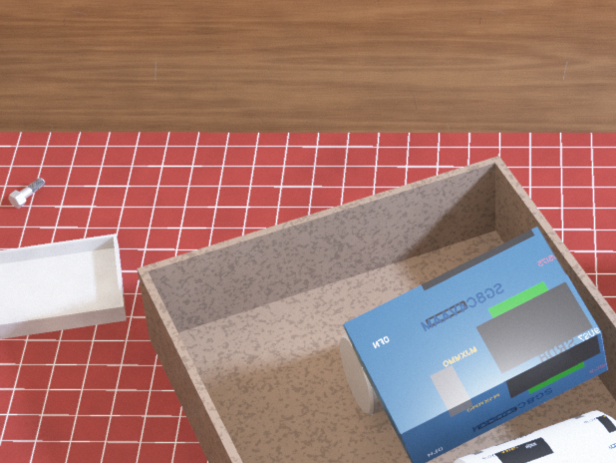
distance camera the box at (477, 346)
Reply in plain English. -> The z-distance from the camera to the box at (477, 346) is 4.4ft.
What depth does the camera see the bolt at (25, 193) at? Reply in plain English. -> In camera coordinates, the bolt at (25, 193) has a depth of 5.4ft.
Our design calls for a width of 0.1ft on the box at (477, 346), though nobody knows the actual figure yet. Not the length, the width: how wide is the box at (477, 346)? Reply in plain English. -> In reality, the box at (477, 346) is 0.5ft wide.
